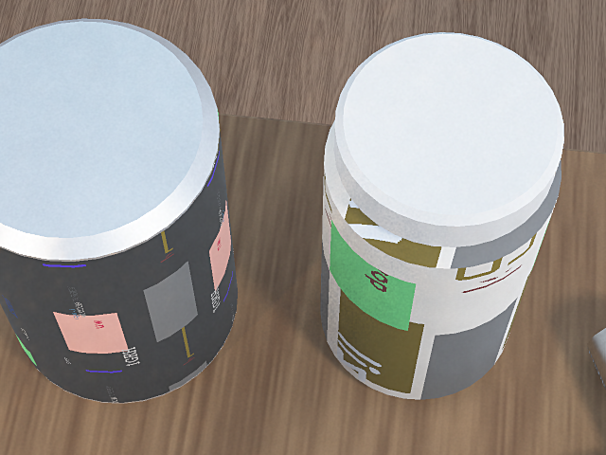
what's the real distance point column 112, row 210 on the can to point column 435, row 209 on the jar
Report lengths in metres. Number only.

0.08

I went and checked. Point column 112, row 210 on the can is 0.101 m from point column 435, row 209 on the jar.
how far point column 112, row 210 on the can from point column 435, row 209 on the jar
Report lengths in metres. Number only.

0.101

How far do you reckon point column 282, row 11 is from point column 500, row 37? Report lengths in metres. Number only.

0.281

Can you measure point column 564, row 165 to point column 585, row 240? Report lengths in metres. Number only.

0.038

